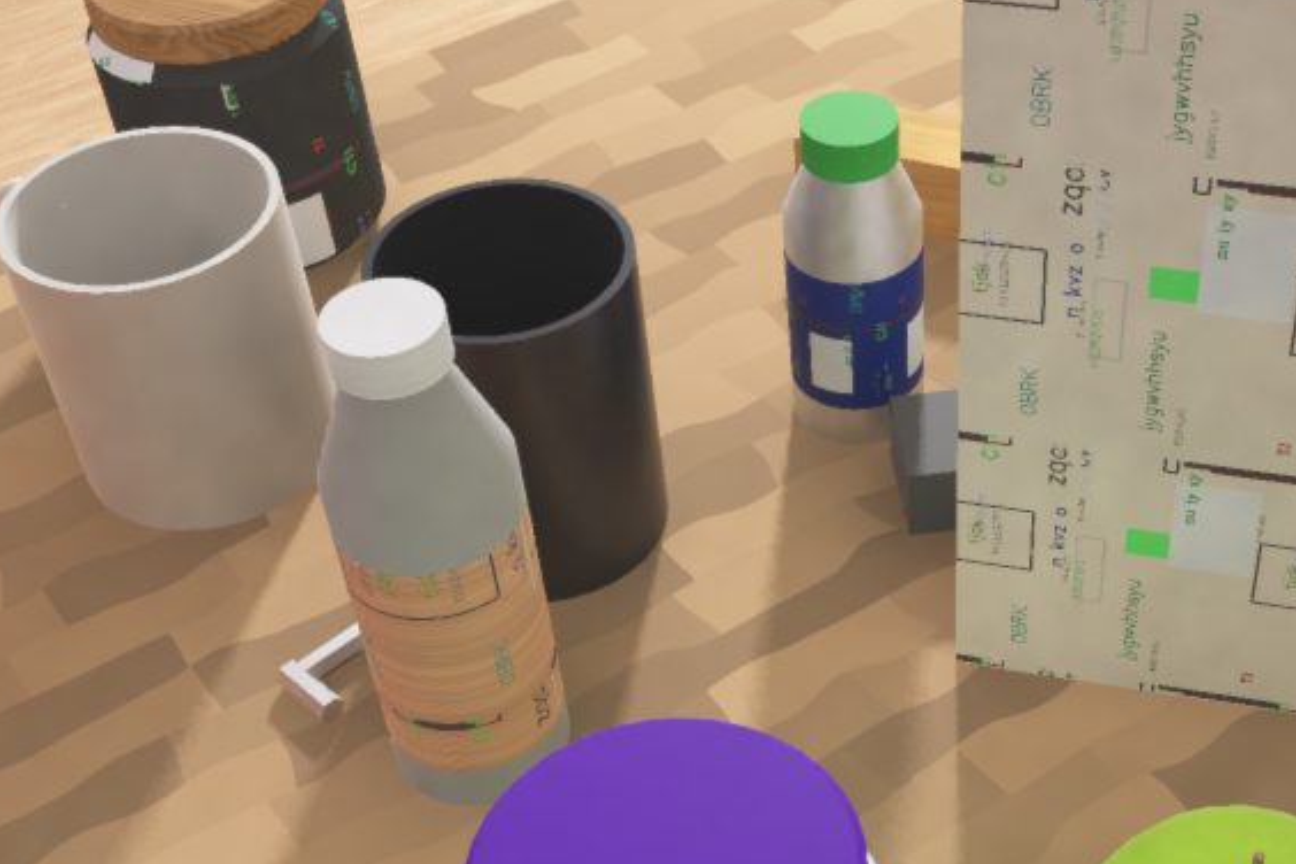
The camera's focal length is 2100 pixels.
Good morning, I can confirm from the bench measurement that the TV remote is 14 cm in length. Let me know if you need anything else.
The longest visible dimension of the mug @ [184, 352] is 13 cm.
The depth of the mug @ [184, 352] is 62 cm.
